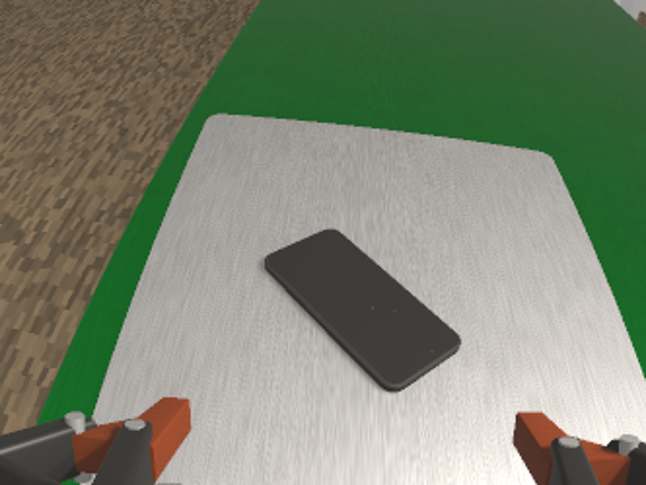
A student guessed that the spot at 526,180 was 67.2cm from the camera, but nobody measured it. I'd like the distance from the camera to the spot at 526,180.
The depth is 54.2cm.
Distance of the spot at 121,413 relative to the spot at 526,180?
Straight line: 42.3cm.
